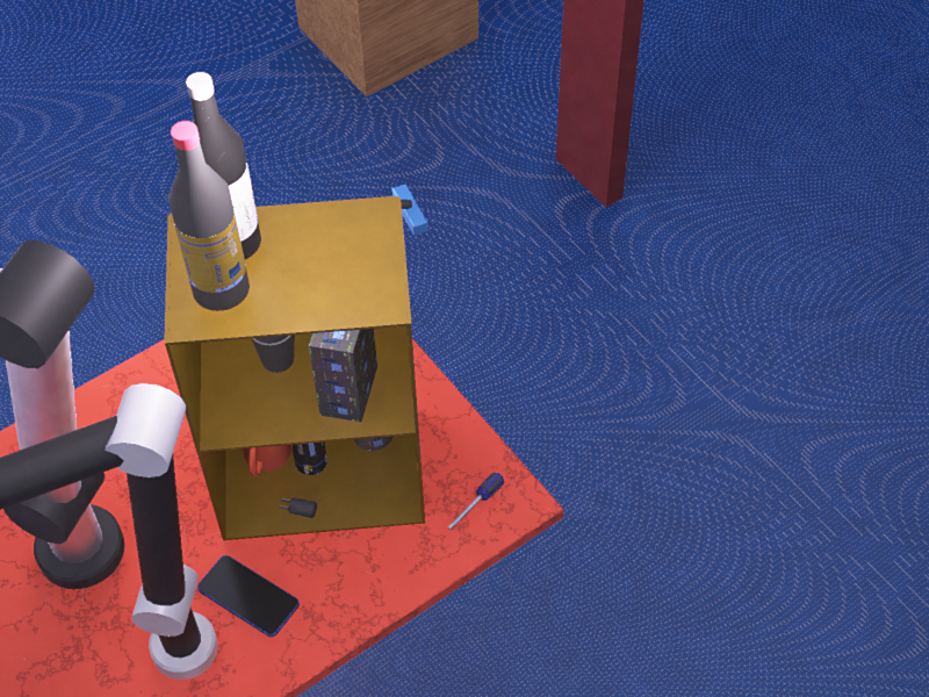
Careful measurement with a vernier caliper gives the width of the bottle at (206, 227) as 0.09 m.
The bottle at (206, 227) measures 0.09 m across.
